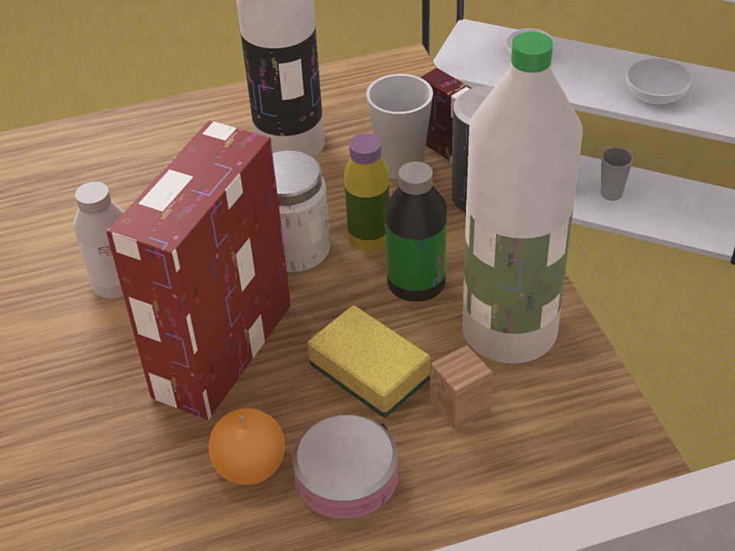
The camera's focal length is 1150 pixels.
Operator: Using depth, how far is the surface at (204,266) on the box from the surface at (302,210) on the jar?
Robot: 17.9 centimeters.
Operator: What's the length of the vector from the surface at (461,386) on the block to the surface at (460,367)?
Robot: 2.1 centimeters.
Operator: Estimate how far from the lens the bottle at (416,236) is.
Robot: 103 centimeters.
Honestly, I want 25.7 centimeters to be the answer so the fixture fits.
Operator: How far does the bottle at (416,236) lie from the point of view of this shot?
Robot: 103 centimeters.
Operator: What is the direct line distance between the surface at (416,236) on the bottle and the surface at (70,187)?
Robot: 41.5 centimeters.
